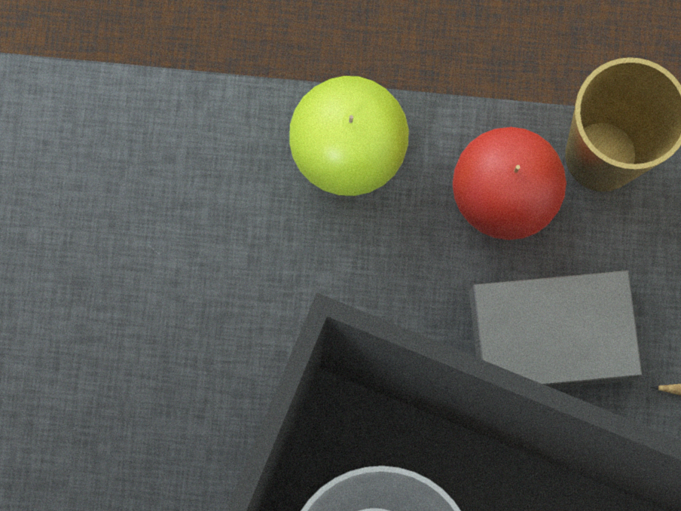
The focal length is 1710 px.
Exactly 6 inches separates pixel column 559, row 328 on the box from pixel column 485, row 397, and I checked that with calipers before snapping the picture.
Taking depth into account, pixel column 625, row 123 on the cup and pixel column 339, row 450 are 11 inches apart.
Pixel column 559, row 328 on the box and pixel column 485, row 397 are 6 inches apart.
